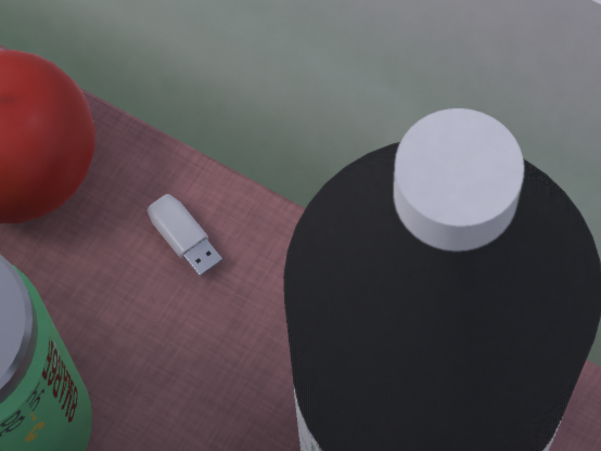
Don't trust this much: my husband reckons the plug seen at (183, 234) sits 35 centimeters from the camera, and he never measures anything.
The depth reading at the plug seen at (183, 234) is 71.9 centimeters.
